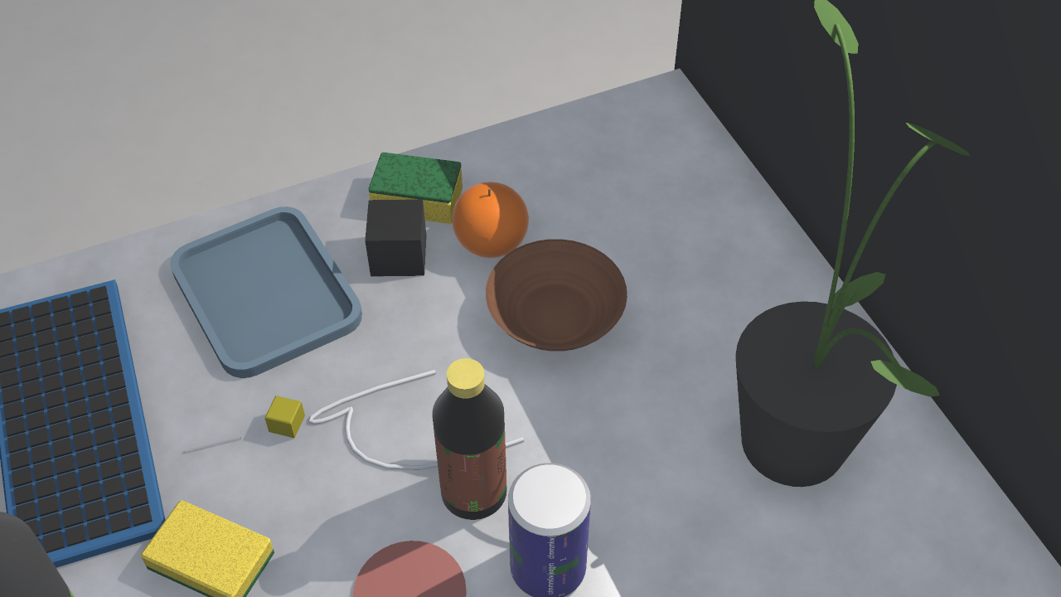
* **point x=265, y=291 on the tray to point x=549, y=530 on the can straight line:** 456 millimetres
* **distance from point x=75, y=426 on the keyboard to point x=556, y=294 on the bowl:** 478 millimetres
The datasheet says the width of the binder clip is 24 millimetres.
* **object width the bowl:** 139 millimetres
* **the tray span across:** 148 millimetres
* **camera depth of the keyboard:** 1179 millimetres
